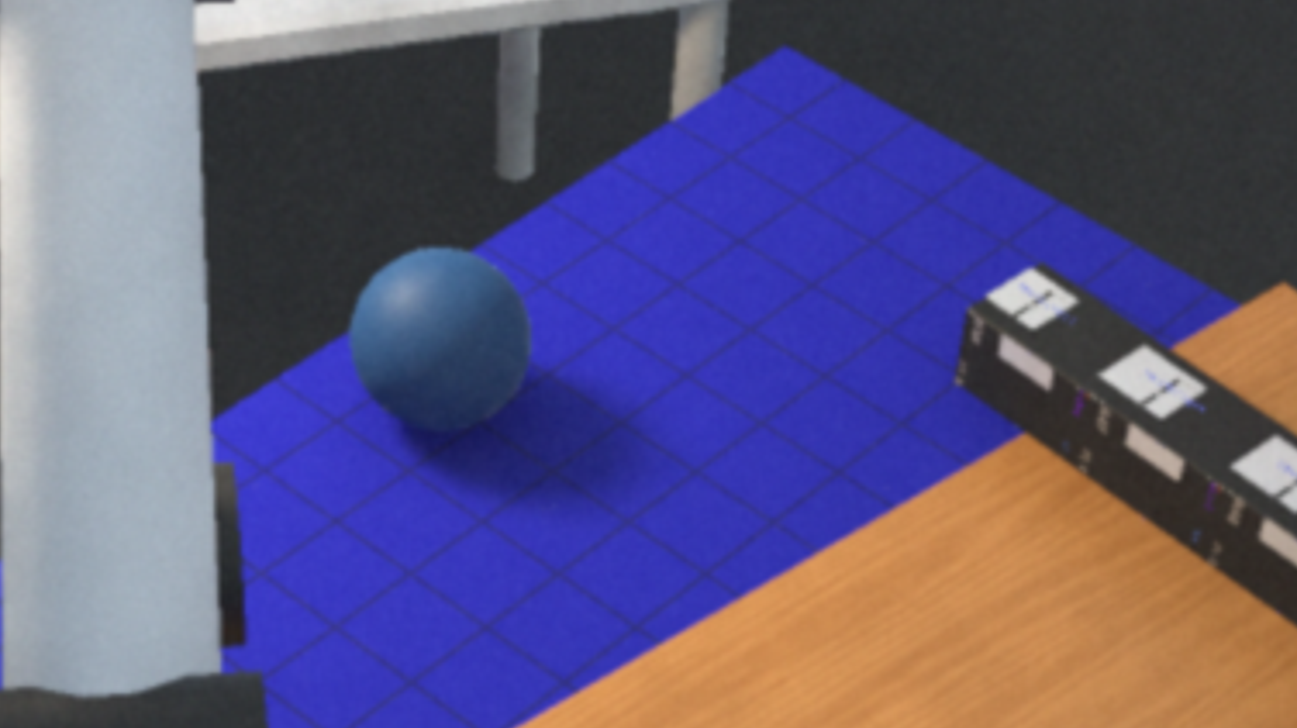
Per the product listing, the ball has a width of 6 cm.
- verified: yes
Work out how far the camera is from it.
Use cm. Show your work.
Physical size = 6.0 cm, as given
Opposite edges: (353, 339), (529, 339)
Size in the image = 529 - 353 = 176 px
Focal length ≈ 3400 px
Distance = focal length · physical size / size in the image = 3400 · 6.0 / 176 = 115.9 cm
